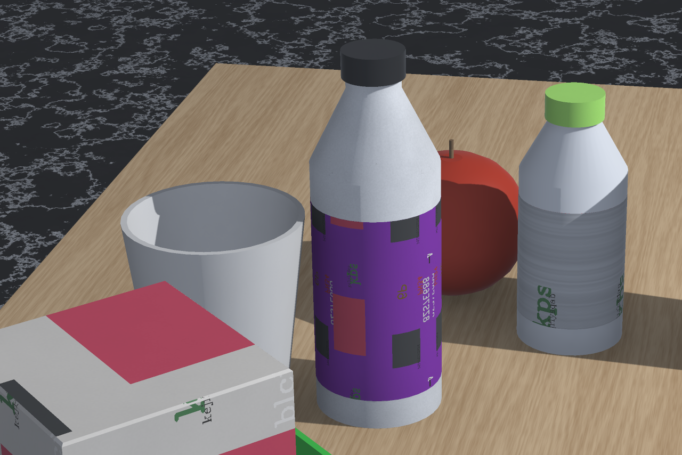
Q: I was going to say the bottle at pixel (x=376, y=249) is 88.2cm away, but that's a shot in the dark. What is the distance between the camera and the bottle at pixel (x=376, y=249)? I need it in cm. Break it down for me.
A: True span ~ 18.7 cm
Edges: (374, 39), (376, 428)
Span in the image = sqrt((376 - 374)**2 + (428 - 39)**2) = 389 px
Focal length ~ 1980 px
Distance = focal length * true span / span in the image = 1980 * 18.7 / 389 = 95.2 cm
